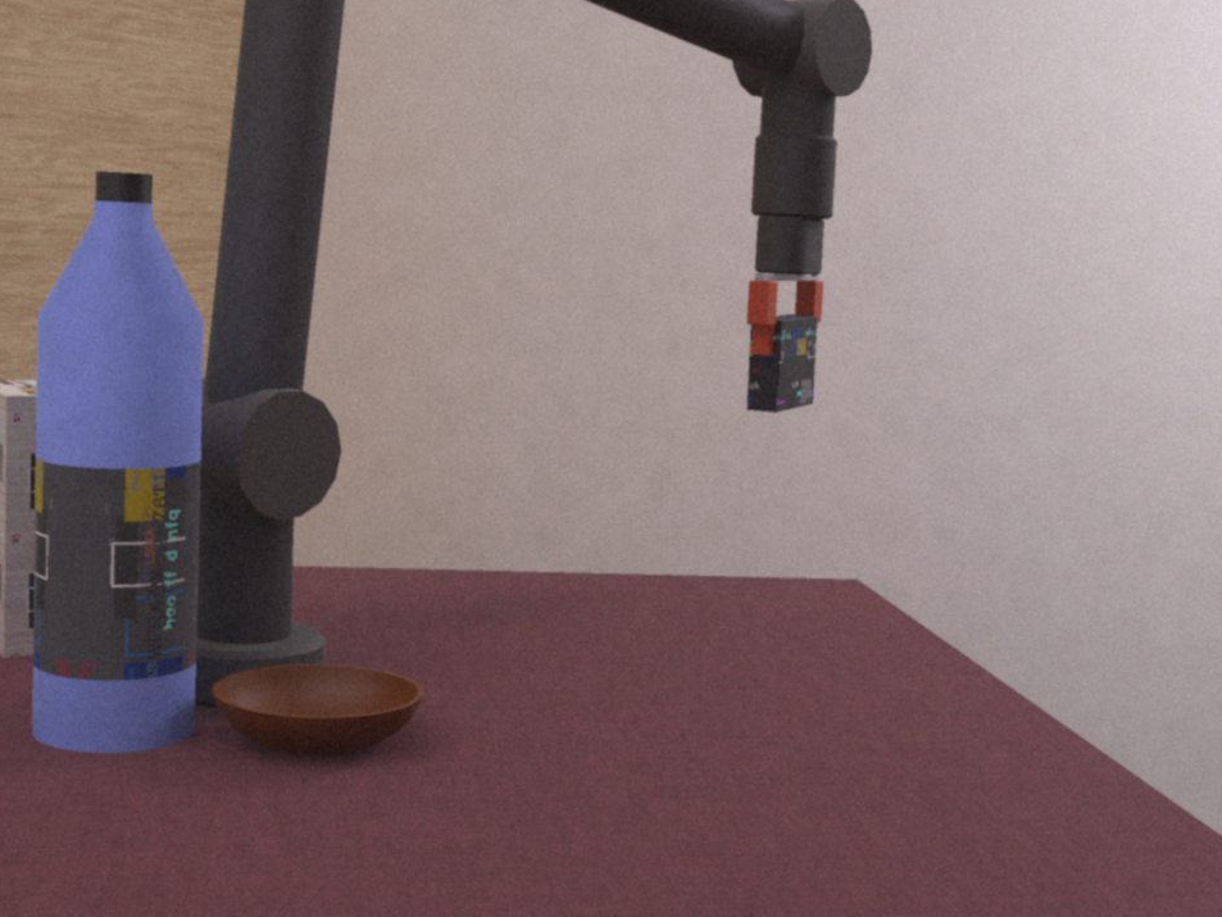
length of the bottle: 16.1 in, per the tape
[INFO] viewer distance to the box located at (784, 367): 75.2 in.
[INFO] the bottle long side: 16.1 in.
